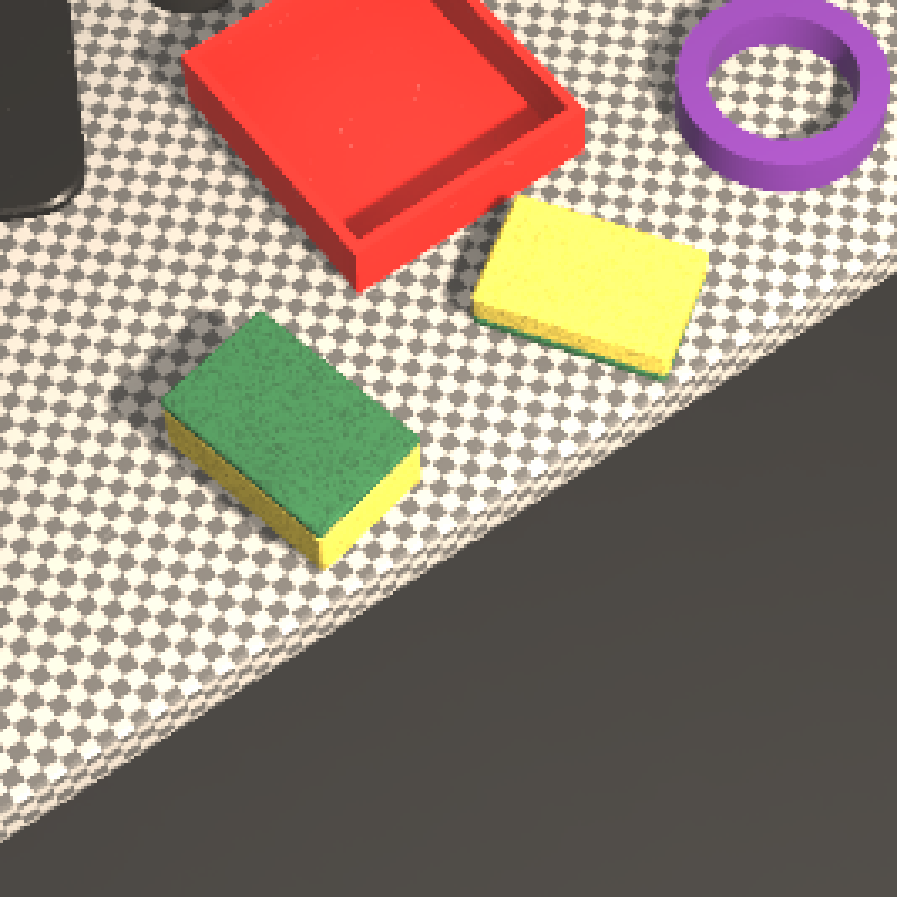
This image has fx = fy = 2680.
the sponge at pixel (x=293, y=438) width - 0.07 m
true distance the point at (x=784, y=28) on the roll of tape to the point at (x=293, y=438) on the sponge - 0.34 m
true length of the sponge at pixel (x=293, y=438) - 0.11 m
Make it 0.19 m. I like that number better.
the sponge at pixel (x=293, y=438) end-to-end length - 0.11 m
